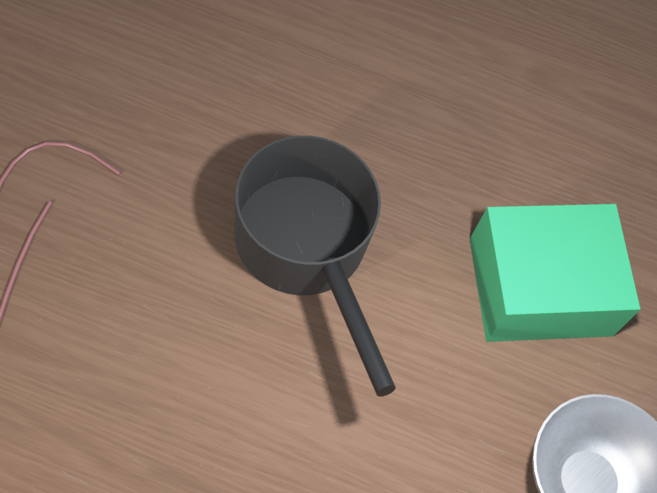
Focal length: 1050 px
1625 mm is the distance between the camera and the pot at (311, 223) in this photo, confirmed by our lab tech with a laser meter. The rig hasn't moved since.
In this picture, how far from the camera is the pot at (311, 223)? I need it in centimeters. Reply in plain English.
In camera coordinates, the pot at (311, 223) has a depth of 162.5 centimeters.
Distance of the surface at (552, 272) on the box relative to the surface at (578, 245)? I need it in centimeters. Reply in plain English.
In the real scene, the surface at (552, 272) on the box and the surface at (578, 245) are separated by 6.4 centimeters, point to point.
